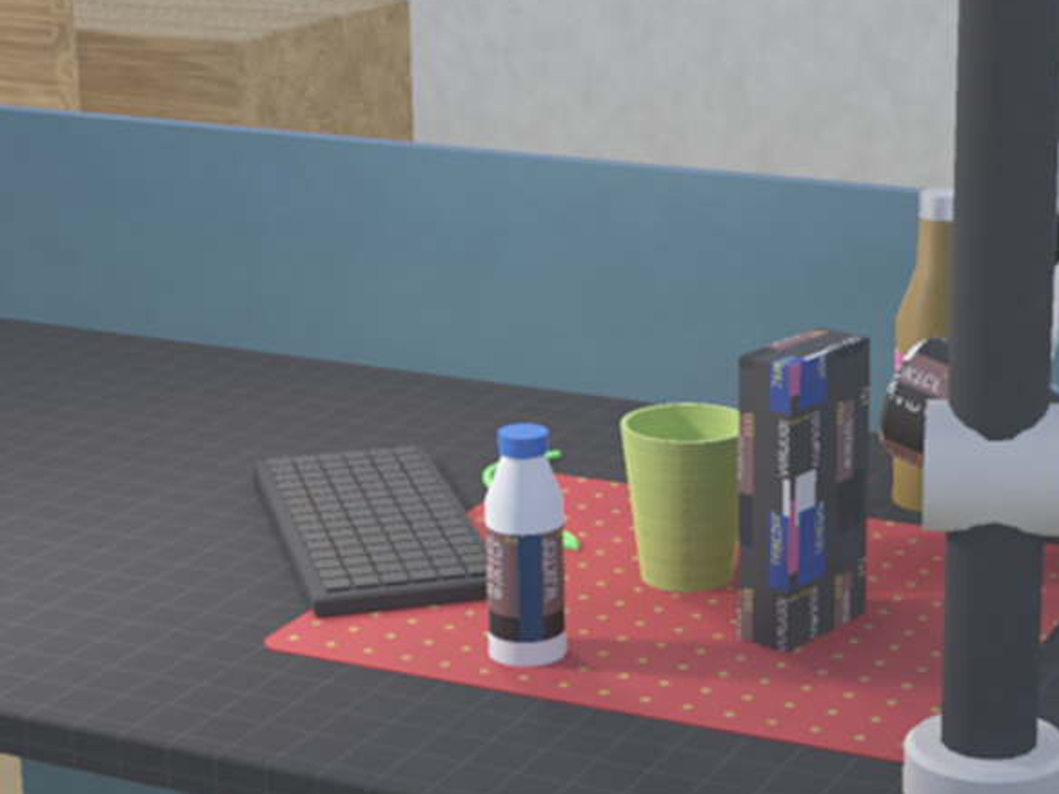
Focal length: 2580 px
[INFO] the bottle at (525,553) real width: 0.05 m
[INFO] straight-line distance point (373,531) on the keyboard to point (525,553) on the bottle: 0.24 m
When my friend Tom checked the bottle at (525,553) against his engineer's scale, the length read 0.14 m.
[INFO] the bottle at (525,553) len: 0.14 m
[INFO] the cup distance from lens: 1.57 m
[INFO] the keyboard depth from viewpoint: 1.65 m
